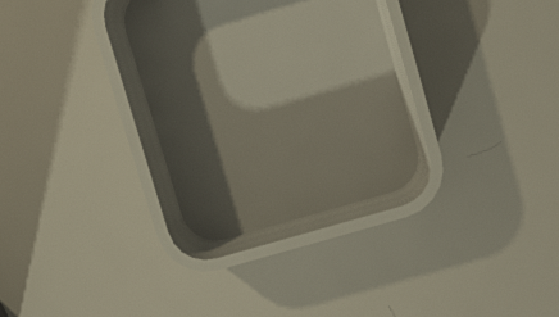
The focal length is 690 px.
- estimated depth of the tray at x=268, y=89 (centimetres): 31.9
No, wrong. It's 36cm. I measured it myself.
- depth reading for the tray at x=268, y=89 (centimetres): 36
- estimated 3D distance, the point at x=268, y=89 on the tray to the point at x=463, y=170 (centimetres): 11.2
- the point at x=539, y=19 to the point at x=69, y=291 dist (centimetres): 28.9
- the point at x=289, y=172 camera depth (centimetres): 36.5
